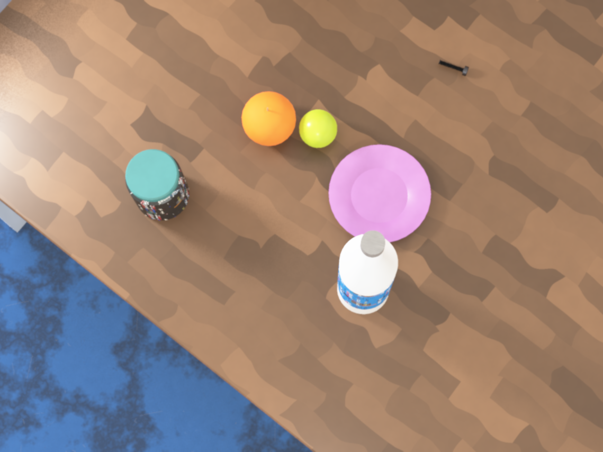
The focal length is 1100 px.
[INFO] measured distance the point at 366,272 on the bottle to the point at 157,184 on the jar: 1 ft.
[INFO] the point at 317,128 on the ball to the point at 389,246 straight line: 1 ft.
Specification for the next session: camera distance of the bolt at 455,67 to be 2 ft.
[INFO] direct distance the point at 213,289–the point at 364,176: 1 ft.
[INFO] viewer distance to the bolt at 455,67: 6 ft.
